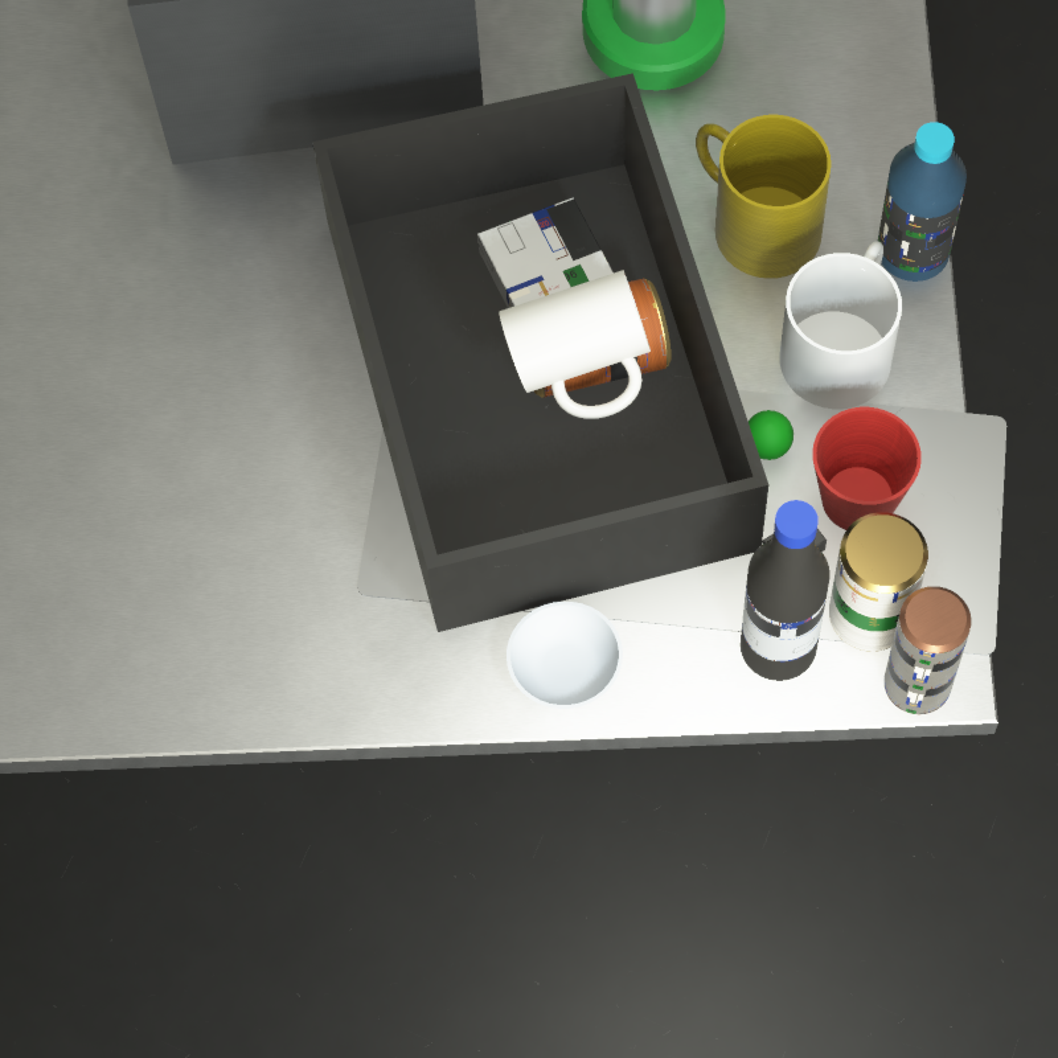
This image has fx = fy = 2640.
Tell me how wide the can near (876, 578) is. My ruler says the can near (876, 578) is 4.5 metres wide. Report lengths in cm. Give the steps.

4.5 metres can't be right, so I'll go by the picture.
Depth: about 195.2 cm
Edge pixels: (834, 573), (916, 589)
Apparent span = sqrt((916 - 834)^2 + (589 - 573)^2) = 84 px
True span = depth * apparent span / focal length = 195.2 * 84 / 2640 = 6.2 cm
